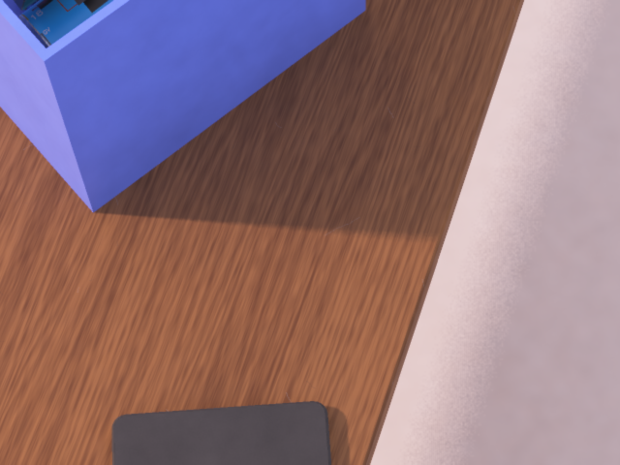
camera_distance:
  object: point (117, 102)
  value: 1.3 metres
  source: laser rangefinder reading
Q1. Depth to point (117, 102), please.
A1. 1.3 metres.

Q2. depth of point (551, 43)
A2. 2.42 metres.

